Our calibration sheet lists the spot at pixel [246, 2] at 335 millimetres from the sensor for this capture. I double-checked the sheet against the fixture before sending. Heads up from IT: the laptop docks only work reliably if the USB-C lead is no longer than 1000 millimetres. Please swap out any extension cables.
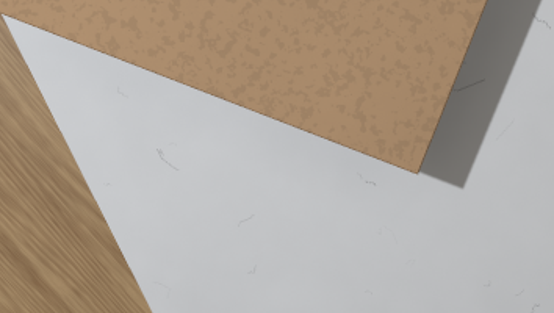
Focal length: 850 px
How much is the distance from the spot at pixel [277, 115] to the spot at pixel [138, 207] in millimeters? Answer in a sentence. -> Measured point to point, the spot at pixel [277, 115] and the spot at pixel [138, 207] are 91 millimetres apart.
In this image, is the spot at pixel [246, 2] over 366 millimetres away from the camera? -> nope
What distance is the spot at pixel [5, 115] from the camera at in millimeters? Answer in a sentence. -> The depth of the spot at pixel [5, 115] is 398 millimetres.
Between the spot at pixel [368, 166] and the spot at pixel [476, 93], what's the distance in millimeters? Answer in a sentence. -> A straight line from the spot at pixel [368, 166] to the spot at pixel [476, 93] would be 57 millimetres long.
